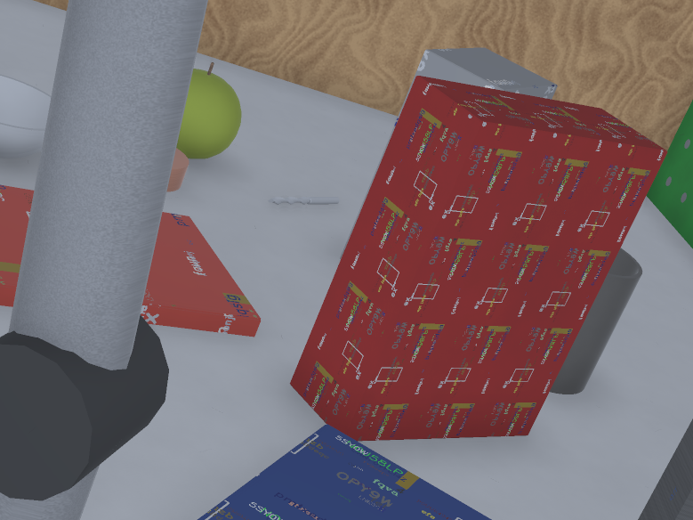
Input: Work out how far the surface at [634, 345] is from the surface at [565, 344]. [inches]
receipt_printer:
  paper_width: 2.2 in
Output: 10.6
